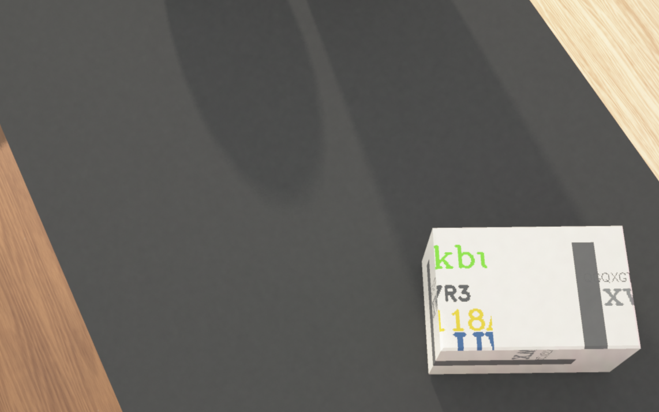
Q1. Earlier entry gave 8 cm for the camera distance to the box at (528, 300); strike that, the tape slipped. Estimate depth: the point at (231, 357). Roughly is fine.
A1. Approx. 32 cm

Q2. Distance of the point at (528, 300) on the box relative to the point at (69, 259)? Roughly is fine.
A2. Approx. 16 cm

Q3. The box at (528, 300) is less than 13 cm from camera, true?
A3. No

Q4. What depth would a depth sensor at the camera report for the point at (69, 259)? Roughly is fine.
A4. Approx. 33 cm

